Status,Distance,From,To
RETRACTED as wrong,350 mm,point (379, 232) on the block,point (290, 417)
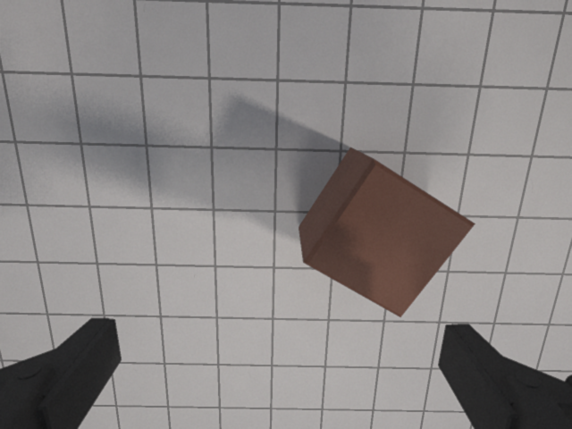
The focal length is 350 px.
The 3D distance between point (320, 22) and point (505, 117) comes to 82 mm.
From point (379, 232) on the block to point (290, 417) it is 125 mm.
